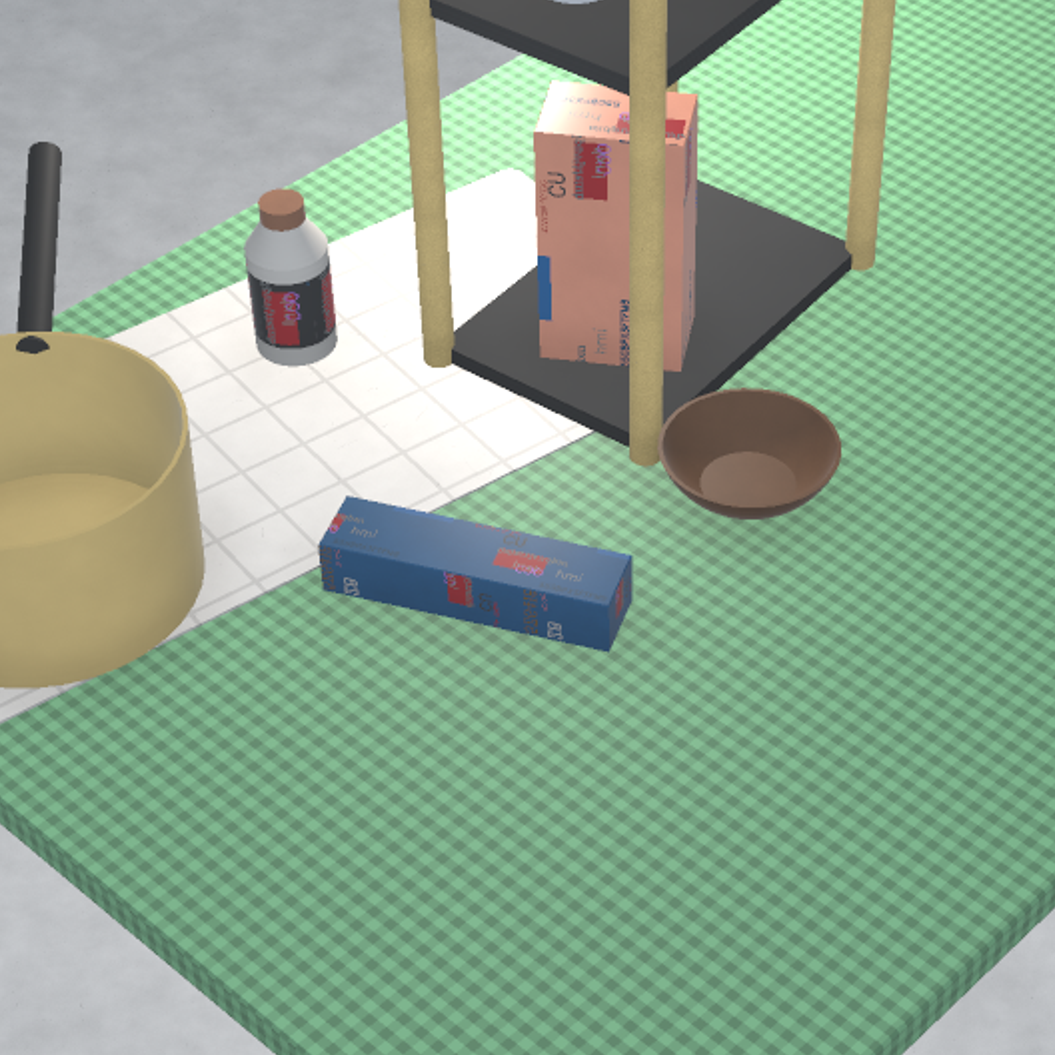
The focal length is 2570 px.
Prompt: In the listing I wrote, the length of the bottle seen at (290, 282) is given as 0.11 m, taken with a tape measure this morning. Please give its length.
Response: 0.11 m

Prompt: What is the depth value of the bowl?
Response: 1.51 m

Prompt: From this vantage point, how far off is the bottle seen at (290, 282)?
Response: 1.52 m

